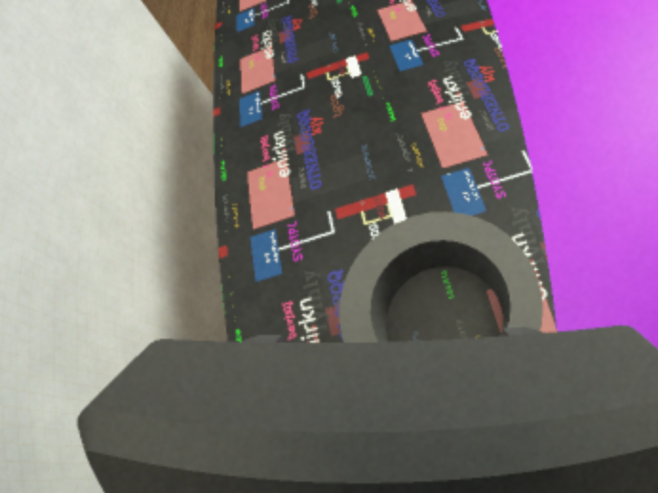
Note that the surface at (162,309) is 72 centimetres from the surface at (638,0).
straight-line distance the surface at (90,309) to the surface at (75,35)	35 centimetres.
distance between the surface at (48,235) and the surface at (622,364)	44 centimetres.
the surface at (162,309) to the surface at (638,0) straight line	72 centimetres.
